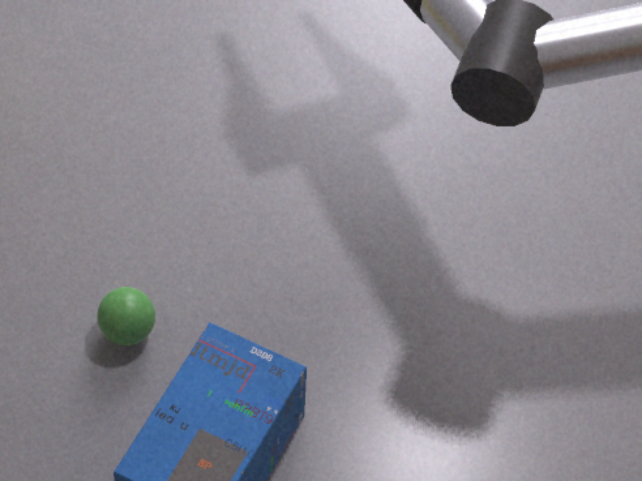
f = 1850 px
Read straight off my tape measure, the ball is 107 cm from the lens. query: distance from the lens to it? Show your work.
Depth ≈ 107.0 cm (from the question)
Answer: 107.0 cm
